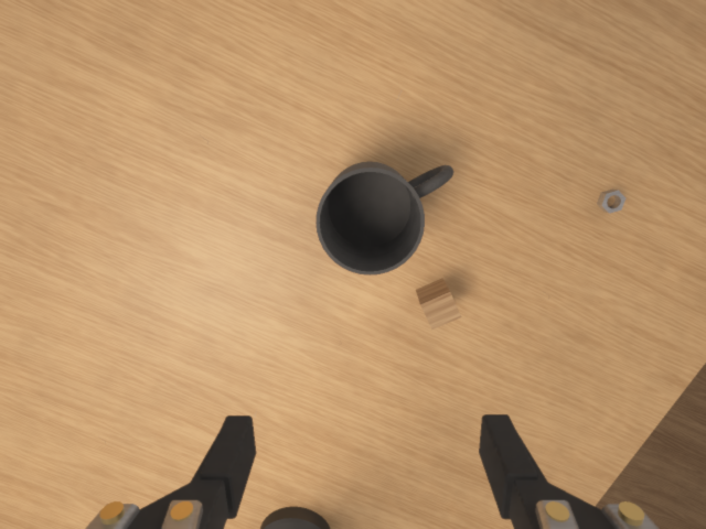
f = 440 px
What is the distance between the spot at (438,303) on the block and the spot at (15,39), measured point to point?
Roughly 448 mm in a straight line.
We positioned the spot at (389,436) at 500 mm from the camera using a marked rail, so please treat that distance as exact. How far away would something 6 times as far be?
That would be 3000 mm.
